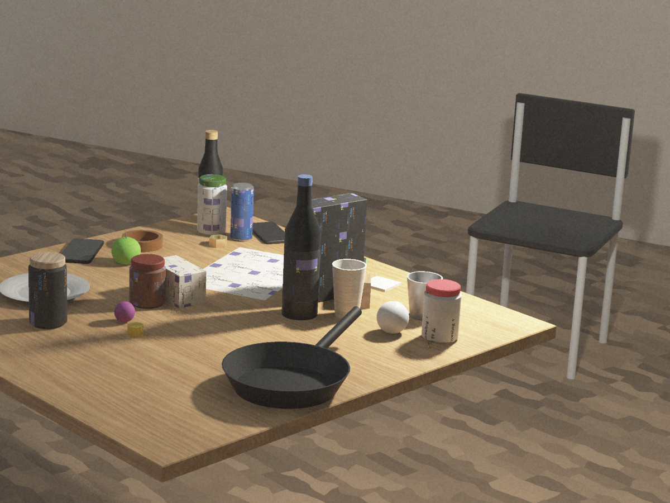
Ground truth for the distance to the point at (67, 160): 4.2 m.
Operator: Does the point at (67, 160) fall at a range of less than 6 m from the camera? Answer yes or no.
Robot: Yes
